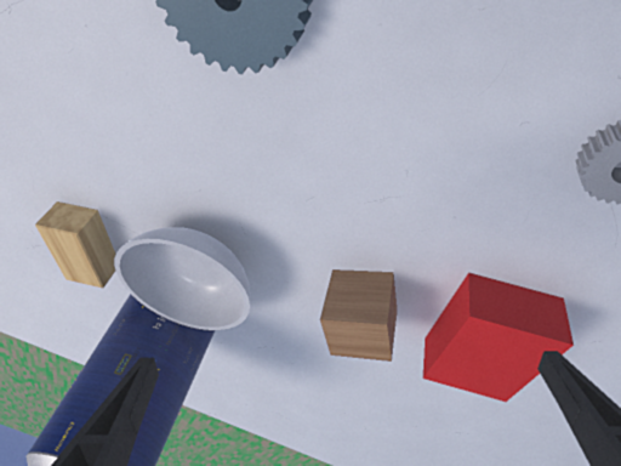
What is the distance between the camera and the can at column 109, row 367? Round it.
about 0.26 m
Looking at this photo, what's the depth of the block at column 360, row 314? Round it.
about 0.23 m
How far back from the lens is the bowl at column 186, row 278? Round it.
about 0.28 m
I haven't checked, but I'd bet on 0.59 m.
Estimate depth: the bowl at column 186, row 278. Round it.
about 0.28 m
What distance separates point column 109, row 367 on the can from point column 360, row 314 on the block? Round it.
about 0.15 m
